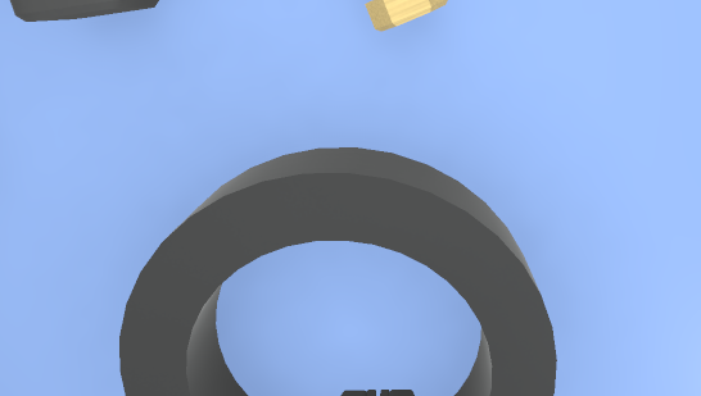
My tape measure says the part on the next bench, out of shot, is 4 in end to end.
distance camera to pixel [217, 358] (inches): 7
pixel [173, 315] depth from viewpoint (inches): 6
